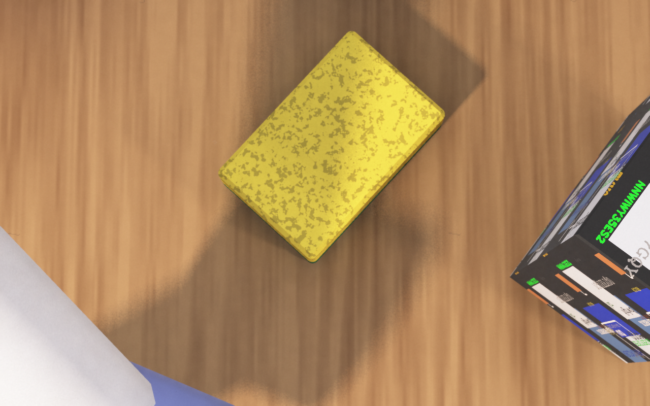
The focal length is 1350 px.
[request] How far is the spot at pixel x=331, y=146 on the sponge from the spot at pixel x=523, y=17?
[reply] 11.1 centimeters
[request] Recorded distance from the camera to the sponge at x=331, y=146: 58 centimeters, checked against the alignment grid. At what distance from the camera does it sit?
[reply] 58 centimeters
